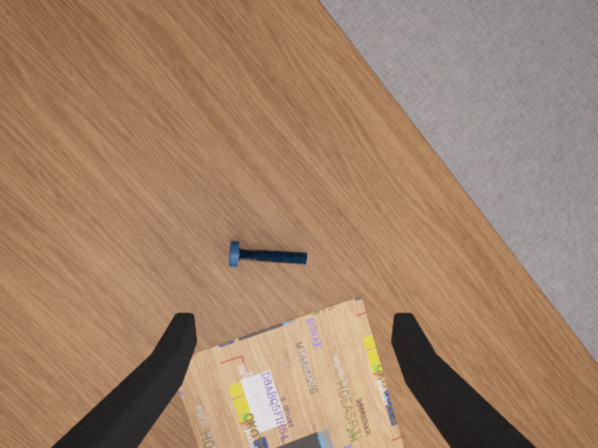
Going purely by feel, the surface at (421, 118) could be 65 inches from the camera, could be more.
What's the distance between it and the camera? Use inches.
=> 57.4
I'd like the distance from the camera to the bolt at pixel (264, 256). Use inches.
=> 18.3
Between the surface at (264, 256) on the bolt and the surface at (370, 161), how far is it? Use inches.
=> 7
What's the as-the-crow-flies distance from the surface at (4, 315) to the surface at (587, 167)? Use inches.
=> 75
